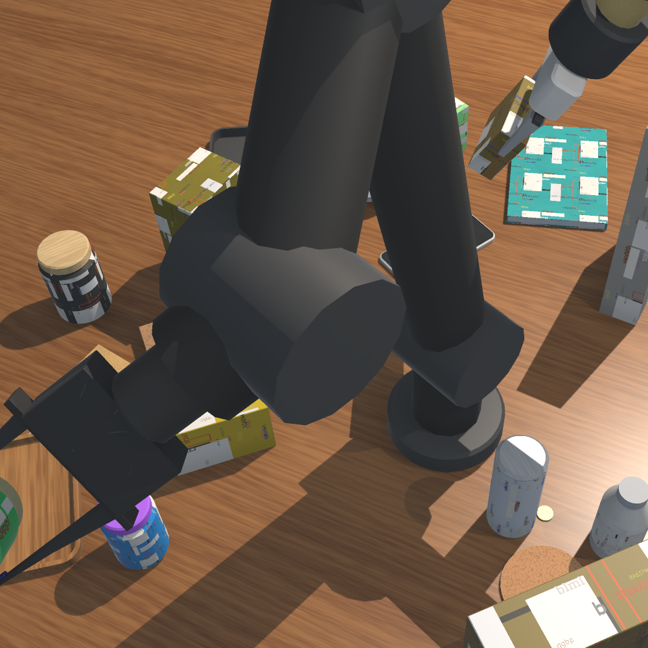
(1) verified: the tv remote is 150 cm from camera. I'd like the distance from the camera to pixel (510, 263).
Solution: 126.6 cm.
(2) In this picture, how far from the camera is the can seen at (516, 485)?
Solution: 92.4 cm.
